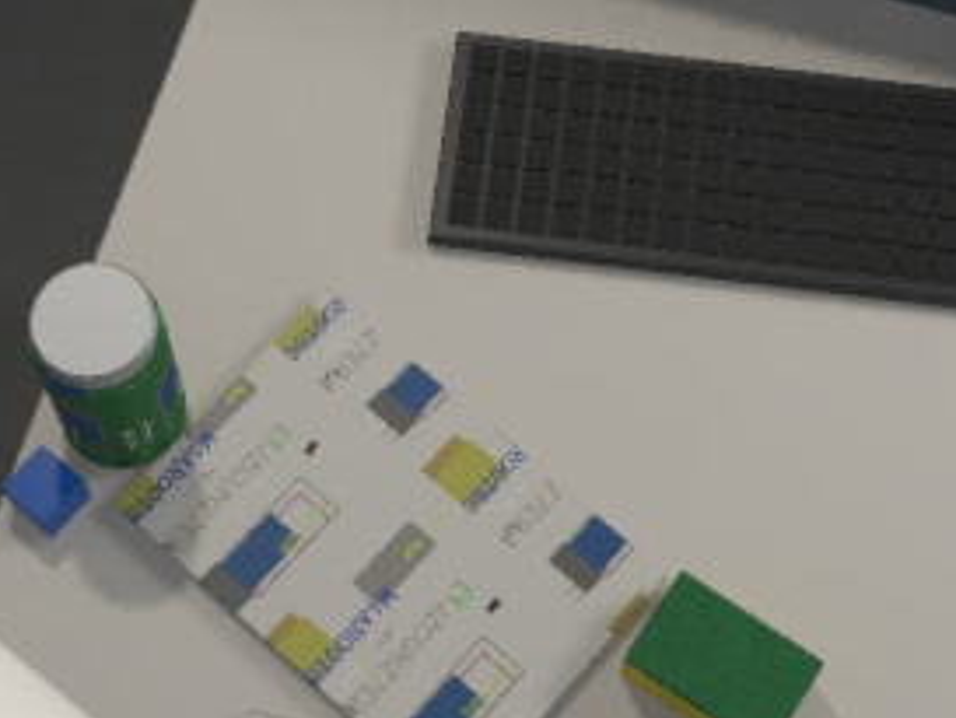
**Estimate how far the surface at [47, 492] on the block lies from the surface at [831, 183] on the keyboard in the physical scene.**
46 centimeters

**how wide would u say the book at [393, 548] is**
16 centimeters

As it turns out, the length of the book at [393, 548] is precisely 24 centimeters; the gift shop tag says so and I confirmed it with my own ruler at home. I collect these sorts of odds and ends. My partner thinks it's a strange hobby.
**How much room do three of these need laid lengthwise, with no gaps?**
72 centimeters

